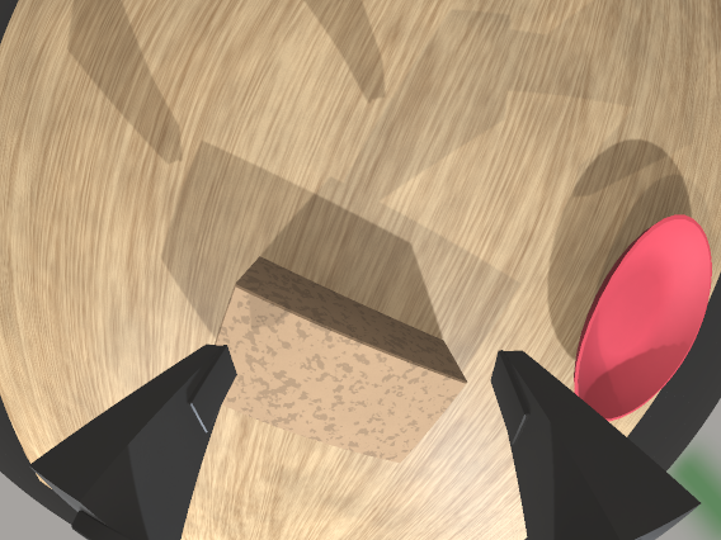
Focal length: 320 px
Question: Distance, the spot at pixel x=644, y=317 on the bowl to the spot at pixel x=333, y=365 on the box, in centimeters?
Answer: Around 24.5 cm, point to point.

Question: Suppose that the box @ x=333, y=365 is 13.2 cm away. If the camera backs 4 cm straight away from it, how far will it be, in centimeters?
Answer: It works out to 17.2 cm.

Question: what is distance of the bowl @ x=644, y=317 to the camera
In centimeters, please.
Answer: Depth: 18.5 cm.

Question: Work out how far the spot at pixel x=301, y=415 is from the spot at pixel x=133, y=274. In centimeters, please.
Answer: 12.6 cm

